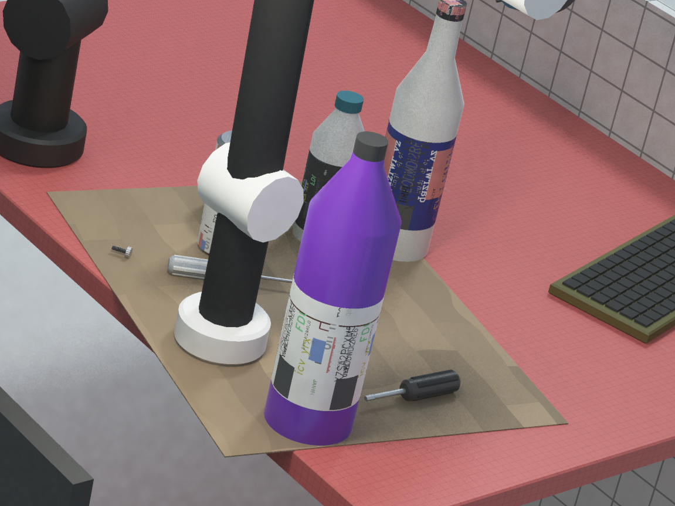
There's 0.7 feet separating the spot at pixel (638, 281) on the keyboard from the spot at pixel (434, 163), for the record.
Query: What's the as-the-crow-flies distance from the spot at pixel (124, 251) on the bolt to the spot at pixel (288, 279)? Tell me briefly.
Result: Straight line: 0.4 feet.
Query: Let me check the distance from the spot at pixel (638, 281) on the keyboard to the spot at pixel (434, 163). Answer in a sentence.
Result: I get 0.7 feet.
